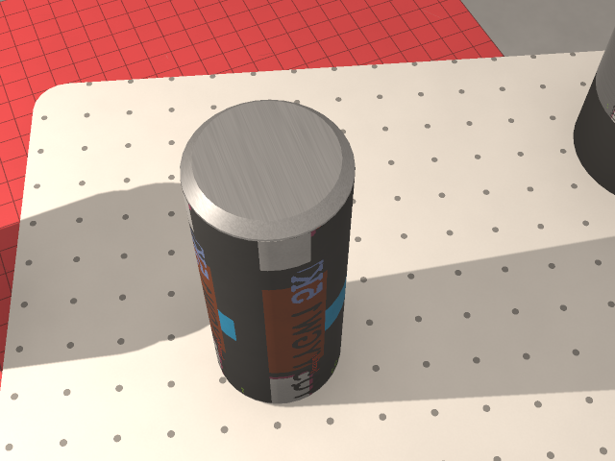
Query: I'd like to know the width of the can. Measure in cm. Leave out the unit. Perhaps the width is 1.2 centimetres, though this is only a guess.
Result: 5.1
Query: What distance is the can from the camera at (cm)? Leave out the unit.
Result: 24.4
